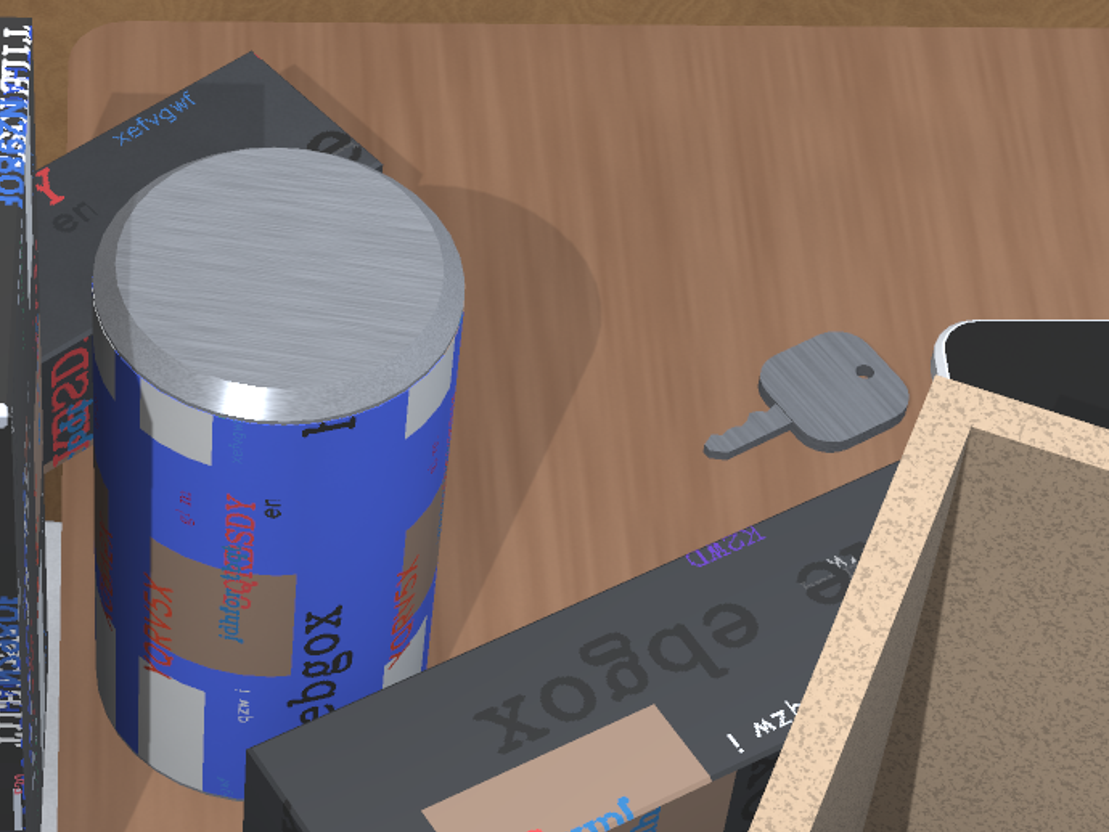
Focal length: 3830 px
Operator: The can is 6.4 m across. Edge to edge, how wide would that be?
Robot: About 6.4 centimeters, going by the photo. Is 6.4 m a typo?
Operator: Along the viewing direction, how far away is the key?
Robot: Roughly 81.7 centimeters.
